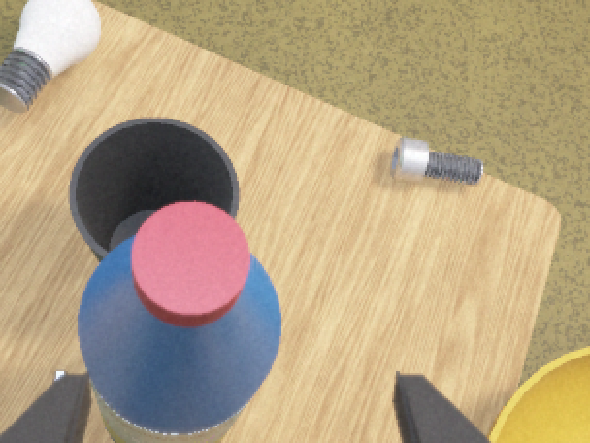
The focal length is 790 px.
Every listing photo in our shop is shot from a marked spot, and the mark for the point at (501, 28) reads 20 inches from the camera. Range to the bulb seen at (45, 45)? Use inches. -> The camera is 15.9 inches from the bulb seen at (45, 45).
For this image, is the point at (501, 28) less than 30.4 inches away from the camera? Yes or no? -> yes
